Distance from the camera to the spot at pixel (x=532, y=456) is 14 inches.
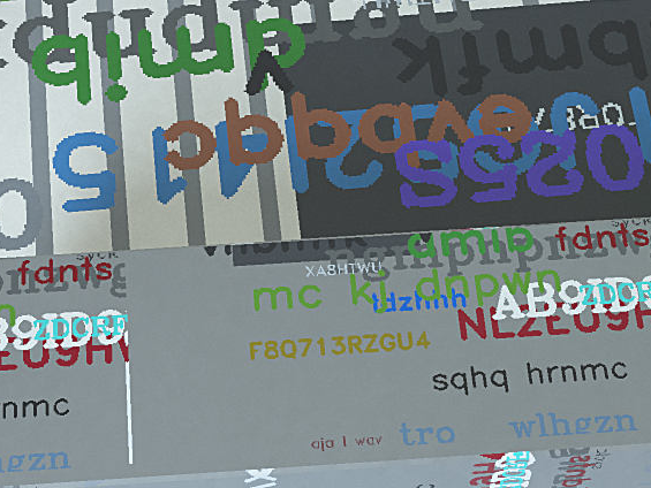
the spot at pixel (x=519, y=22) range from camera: 17.8 inches
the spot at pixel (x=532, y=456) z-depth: 14 inches
